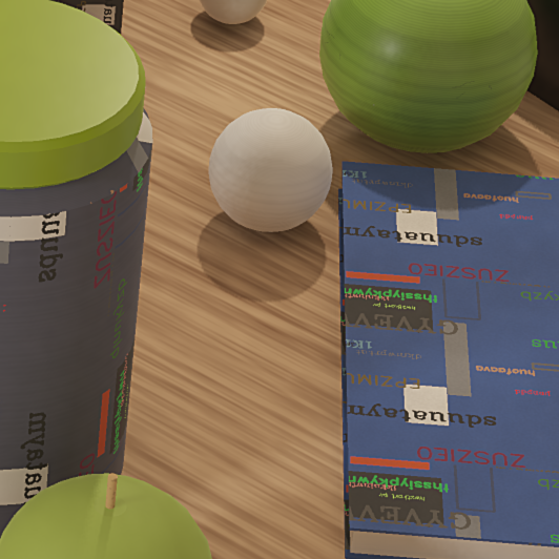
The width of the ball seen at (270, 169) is 4 centimeters.
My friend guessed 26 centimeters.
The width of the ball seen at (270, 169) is 4 centimeters.
